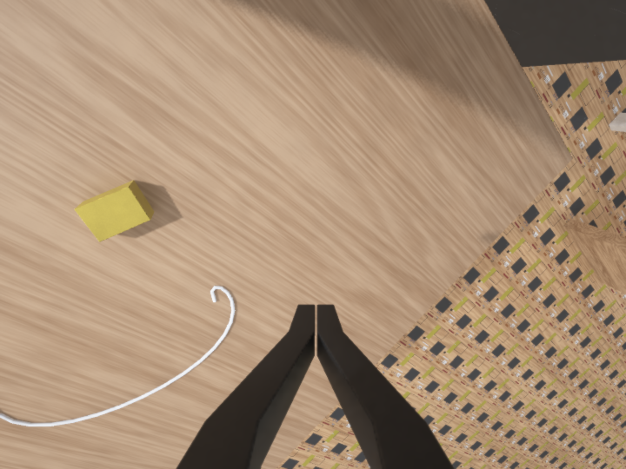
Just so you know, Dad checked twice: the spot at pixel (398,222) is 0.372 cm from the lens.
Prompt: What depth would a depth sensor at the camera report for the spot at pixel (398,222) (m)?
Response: It looks closer to 0.372 metres, so I'd double-check that 0.372 cm.

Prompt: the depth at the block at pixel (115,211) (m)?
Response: 0.267 metres

